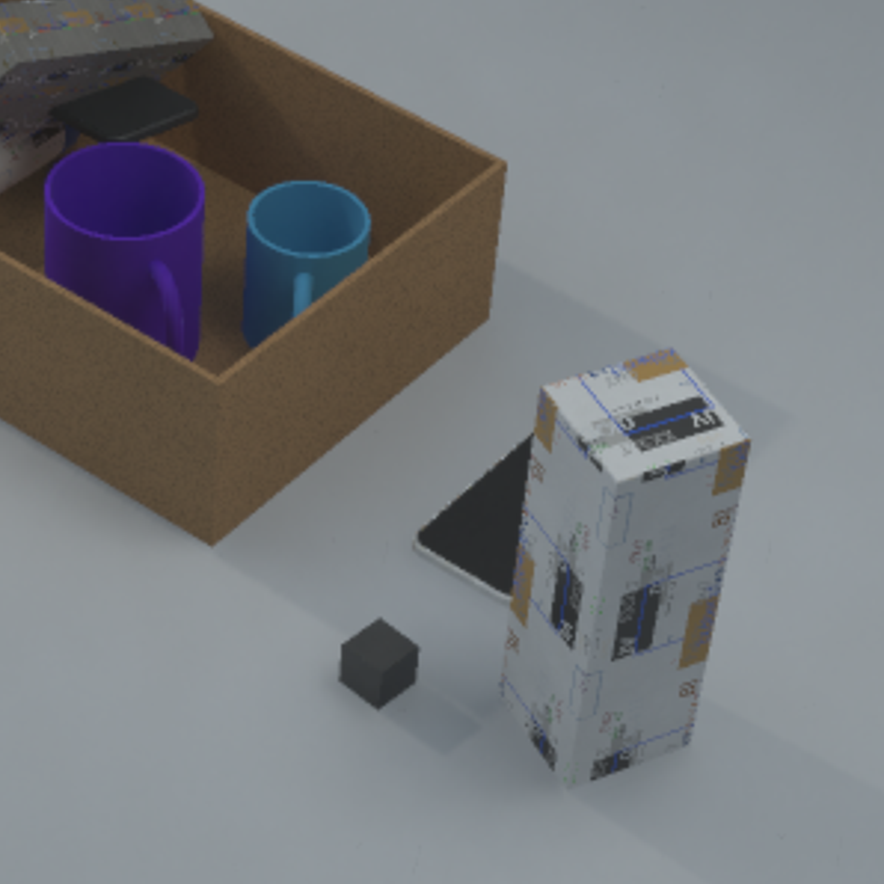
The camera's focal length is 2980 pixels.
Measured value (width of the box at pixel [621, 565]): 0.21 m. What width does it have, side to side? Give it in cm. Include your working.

True size ≈ 21.0 cm (as stated)
So the width is 21.0 cm.
